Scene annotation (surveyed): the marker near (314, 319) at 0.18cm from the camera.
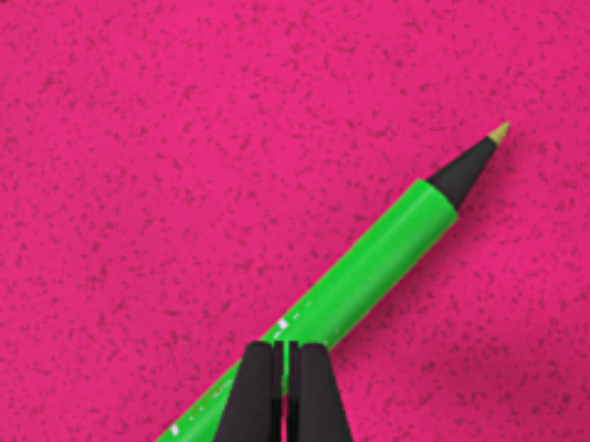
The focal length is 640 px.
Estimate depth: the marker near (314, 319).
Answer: Roughly 13.3cm. The 0.18cm figure must have the wrong number or unit.
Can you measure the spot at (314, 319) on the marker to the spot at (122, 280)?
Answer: 4.9cm
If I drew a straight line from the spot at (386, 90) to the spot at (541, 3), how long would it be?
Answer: 4.9cm
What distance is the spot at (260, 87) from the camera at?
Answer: 15.3cm
